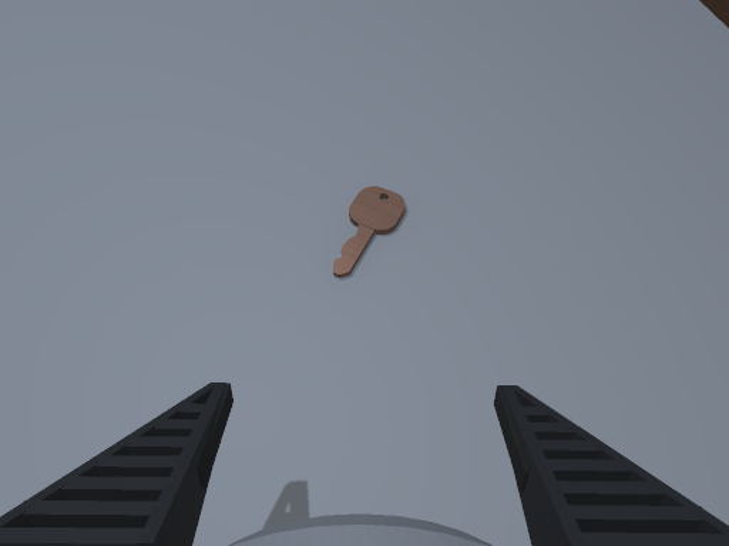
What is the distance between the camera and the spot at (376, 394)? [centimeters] 17.1 cm
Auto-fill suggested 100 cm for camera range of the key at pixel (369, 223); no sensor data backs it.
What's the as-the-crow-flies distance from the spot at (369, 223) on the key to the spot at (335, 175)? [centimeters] 3.5 cm
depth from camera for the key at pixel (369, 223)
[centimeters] 20.6 cm
